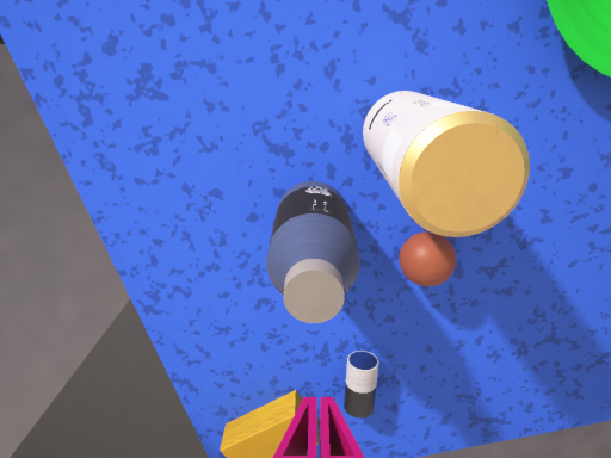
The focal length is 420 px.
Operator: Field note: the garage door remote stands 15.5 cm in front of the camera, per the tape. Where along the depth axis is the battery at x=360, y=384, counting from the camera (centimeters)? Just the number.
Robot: 34.4
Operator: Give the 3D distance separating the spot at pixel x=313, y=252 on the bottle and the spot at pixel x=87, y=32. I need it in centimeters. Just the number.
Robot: 20.8
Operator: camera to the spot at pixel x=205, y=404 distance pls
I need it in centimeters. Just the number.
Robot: 38.6
